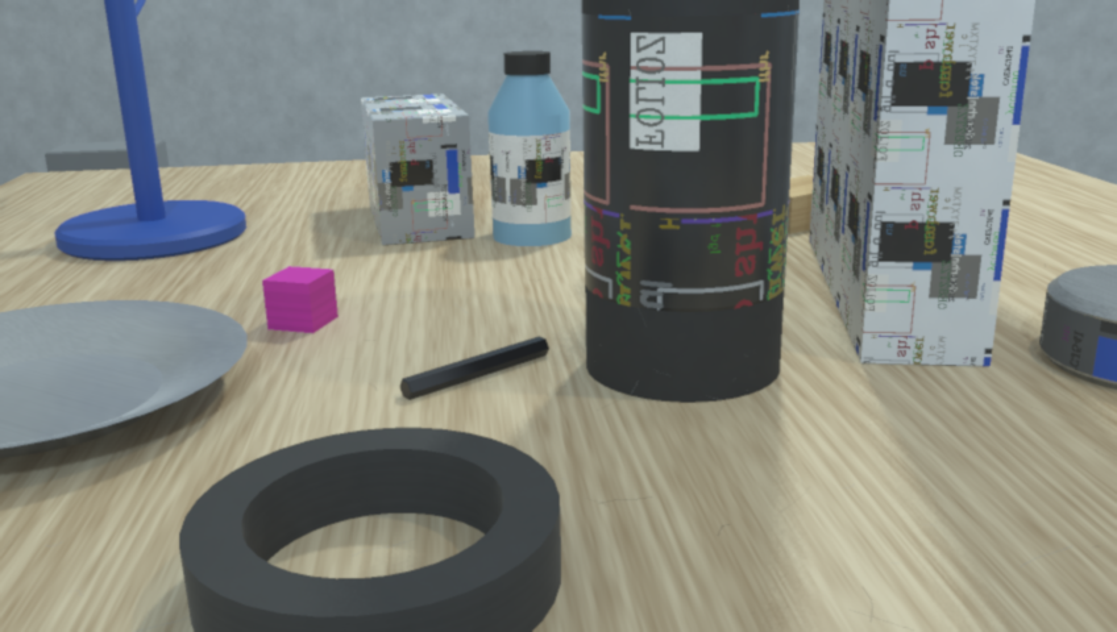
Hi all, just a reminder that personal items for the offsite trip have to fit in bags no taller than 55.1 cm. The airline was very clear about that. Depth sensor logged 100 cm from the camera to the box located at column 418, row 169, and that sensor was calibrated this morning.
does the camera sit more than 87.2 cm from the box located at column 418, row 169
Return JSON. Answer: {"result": true}
